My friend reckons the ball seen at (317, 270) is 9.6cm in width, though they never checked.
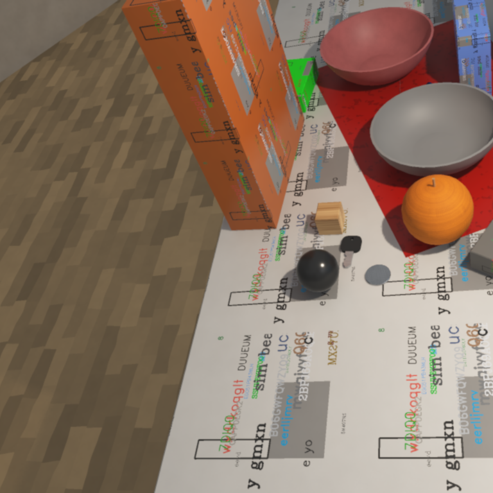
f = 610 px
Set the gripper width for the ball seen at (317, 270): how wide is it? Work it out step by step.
Depth ≈ 59.5 cm
Edges: (296, 270), (338, 270)
Apparent size = 338 - 296 = 42 px
True size = depth × apparent size / focal length = 59.5 × 42 / 610 = 4.1 cm
